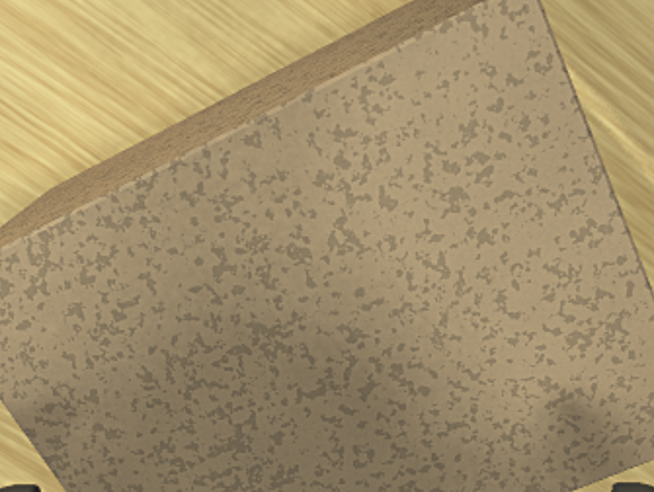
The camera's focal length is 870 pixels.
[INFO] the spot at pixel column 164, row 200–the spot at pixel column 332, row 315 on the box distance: 43 mm
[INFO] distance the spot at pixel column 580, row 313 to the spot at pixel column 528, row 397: 23 mm
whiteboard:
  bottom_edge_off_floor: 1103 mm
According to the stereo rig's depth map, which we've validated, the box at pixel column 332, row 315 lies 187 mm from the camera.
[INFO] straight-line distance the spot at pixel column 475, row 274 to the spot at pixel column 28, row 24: 157 mm
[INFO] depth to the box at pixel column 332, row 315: 187 mm
